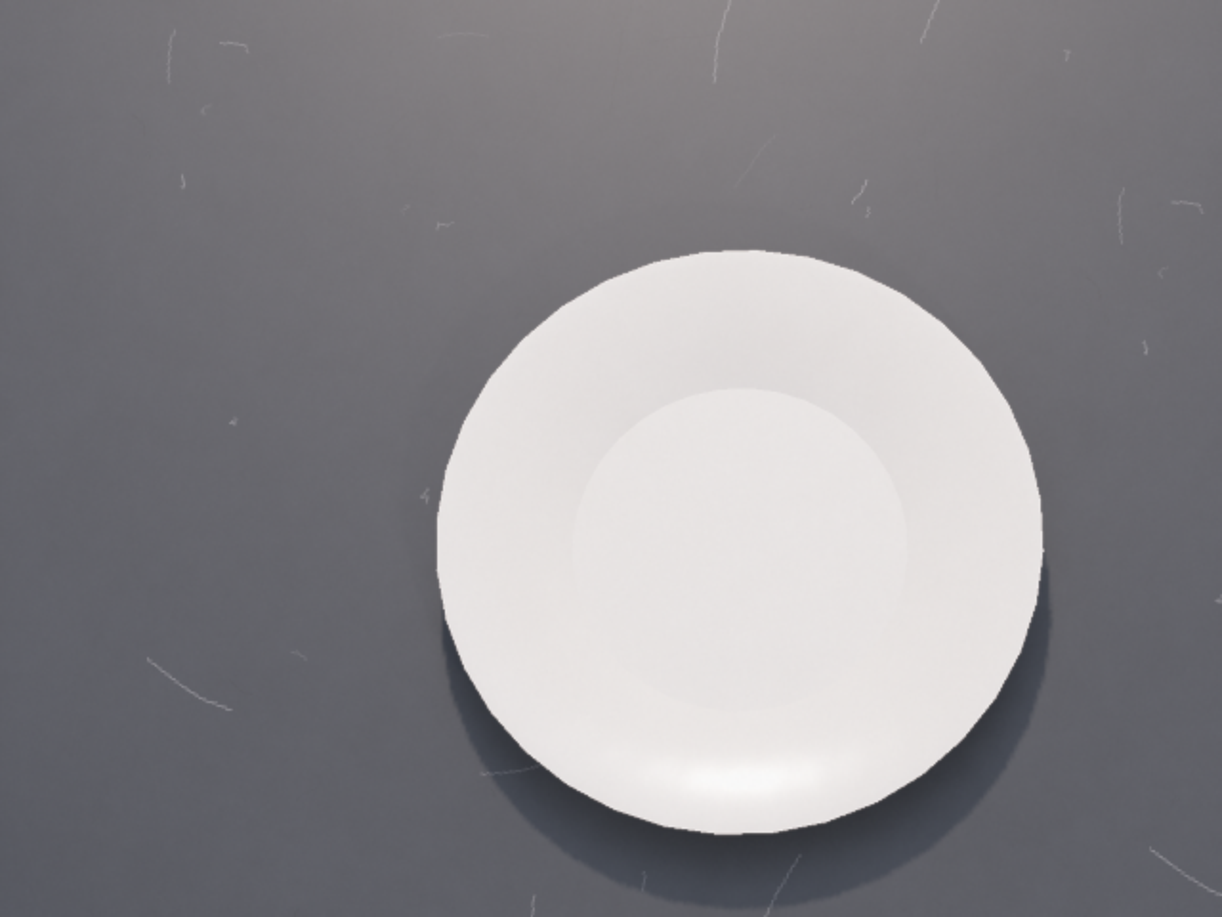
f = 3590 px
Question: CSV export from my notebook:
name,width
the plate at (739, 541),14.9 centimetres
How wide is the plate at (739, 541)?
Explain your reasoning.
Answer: Physical span ≈ 14.9 cm (given)
There's nothing to calculate: the width is 14.9 cm.
